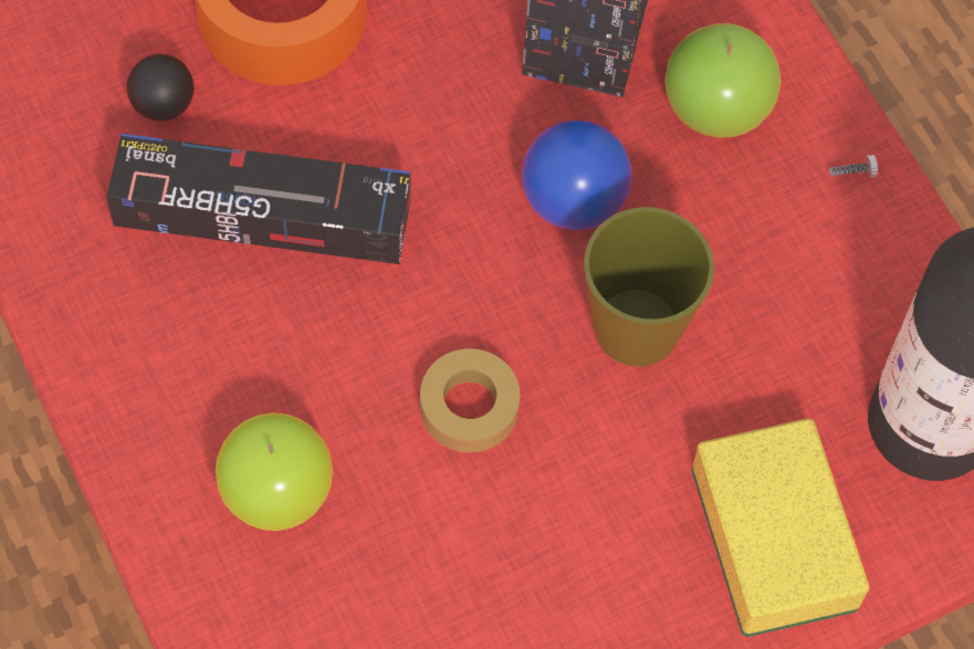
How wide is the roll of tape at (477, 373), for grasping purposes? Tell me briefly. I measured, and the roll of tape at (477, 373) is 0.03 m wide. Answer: 0.03 m wide.
